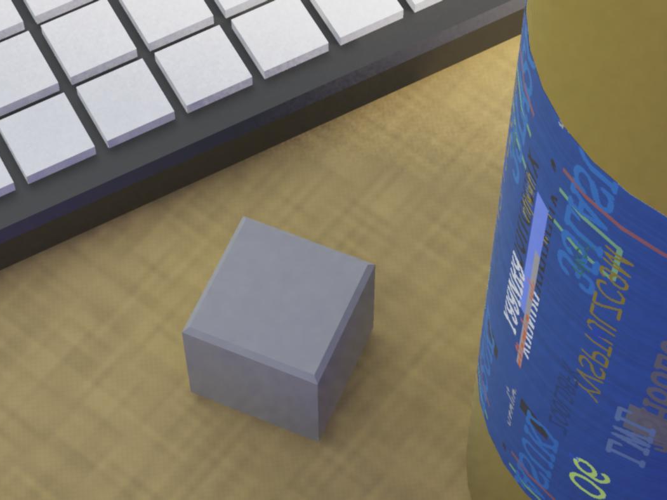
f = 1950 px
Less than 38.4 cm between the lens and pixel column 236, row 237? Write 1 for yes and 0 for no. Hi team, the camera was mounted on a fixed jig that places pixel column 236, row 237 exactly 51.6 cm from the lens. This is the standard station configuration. 0.
